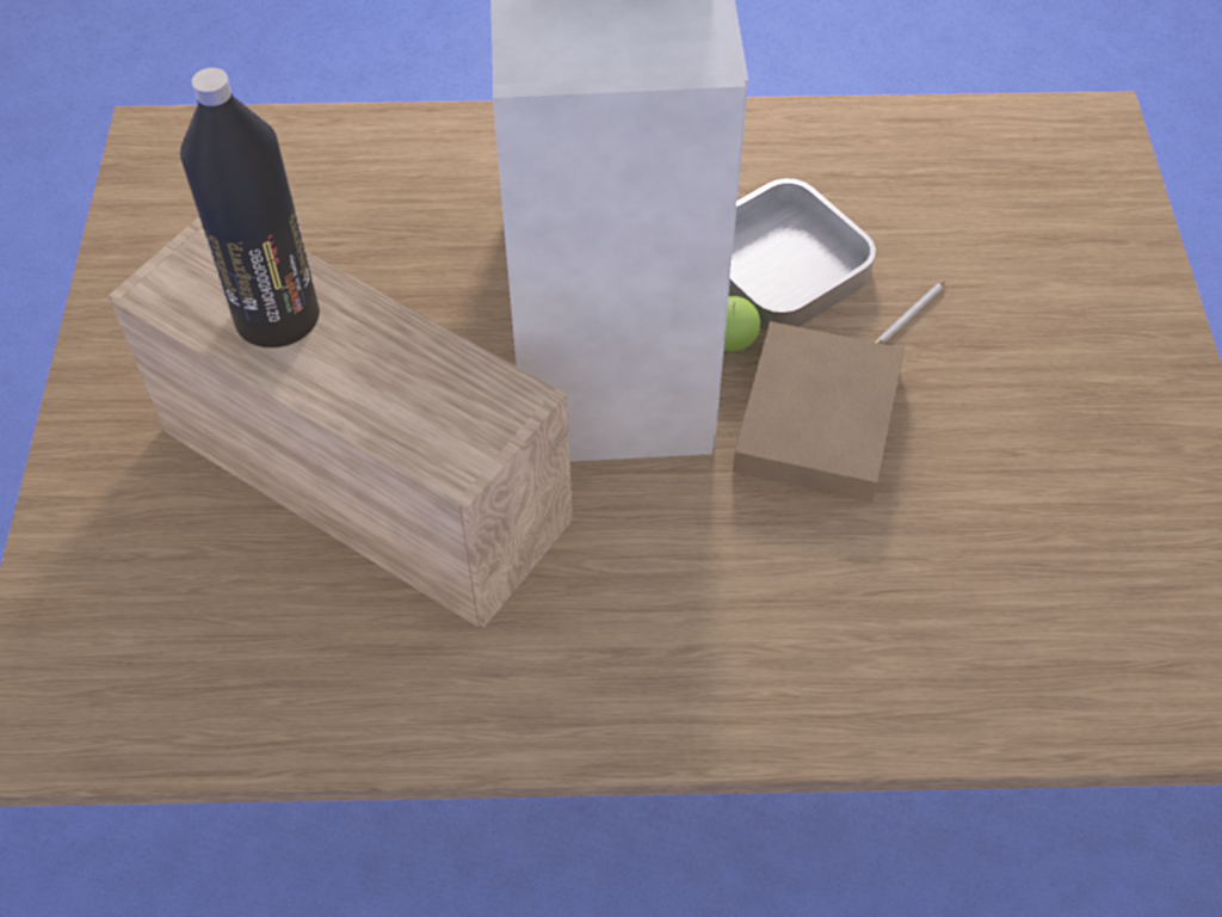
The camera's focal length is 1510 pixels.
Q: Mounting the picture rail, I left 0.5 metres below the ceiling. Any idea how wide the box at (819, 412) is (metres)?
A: 0.16 m.
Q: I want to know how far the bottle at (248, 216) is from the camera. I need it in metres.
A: 1.37 m.
